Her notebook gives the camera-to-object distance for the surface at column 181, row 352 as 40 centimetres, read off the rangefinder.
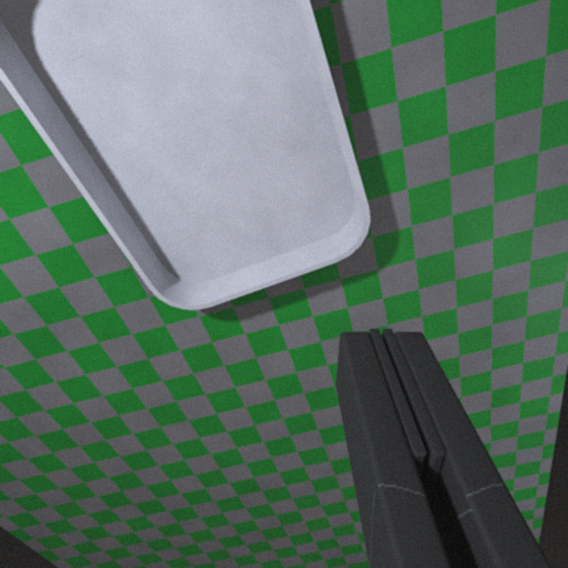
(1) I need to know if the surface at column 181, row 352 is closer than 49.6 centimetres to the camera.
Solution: Yes
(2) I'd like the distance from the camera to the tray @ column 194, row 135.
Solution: The tray @ column 194, row 135 has a depth from the camera of 28.5 centimetres.
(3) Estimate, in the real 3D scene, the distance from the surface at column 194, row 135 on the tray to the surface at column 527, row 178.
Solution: The segment joining the surface at column 194, row 135 on the tray and the surface at column 527, row 178 has a length of 25.3 centimetres.
